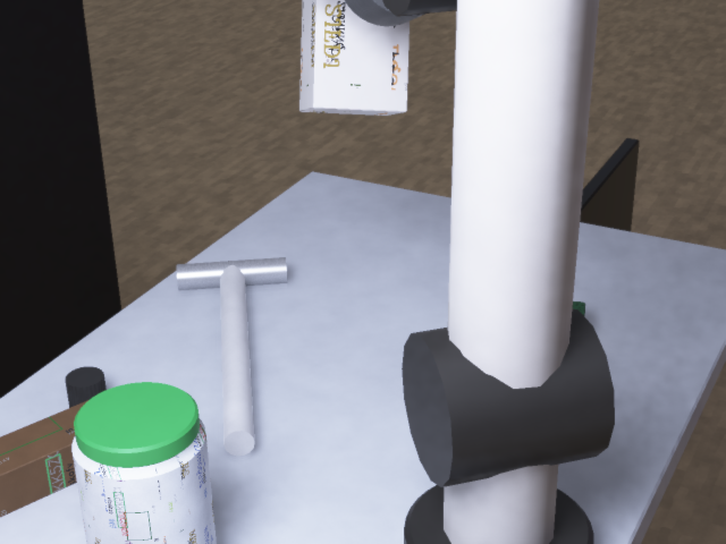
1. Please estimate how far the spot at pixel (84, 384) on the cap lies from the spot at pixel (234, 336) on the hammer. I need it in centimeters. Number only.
14.5
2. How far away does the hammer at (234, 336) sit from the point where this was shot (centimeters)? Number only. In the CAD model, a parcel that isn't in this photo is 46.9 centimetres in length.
109.8
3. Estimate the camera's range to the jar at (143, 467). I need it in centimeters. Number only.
77
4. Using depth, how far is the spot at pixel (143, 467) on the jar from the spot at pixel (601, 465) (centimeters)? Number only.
38.1
